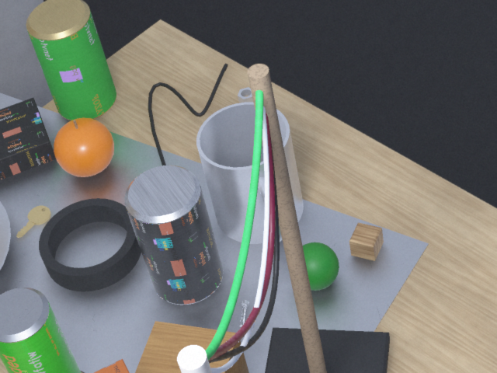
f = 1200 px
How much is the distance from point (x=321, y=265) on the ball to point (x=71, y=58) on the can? 13.7in
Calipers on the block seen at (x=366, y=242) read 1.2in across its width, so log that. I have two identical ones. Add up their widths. 2.4in
